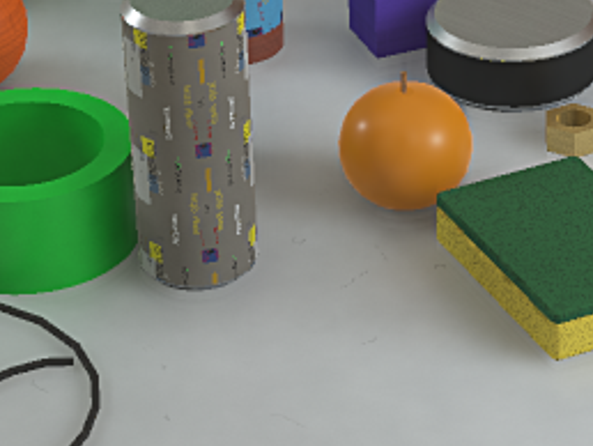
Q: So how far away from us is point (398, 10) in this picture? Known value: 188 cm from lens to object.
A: The camera is 188 cm from point (398, 10).
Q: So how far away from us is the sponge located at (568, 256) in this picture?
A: That's 162 cm.
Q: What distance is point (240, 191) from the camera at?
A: That's 164 cm.
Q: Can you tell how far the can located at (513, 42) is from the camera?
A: The depth is 181 cm.
